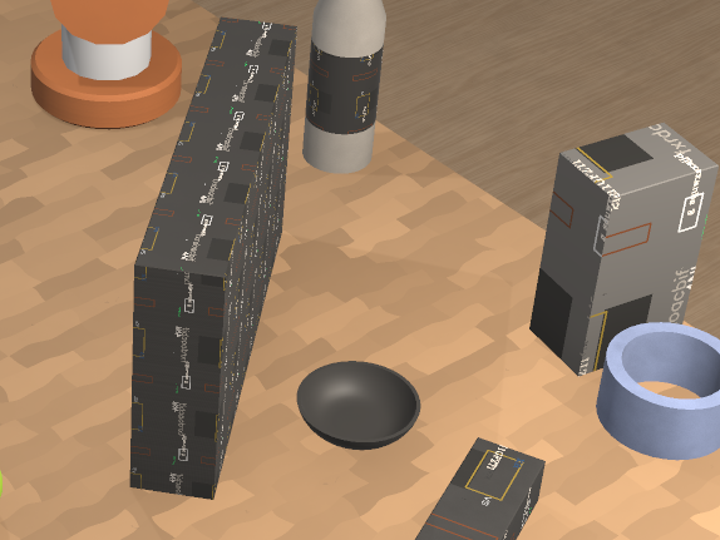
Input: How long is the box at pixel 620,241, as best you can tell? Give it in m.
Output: 0.2
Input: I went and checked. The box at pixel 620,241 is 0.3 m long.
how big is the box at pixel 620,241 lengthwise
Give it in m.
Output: 0.3
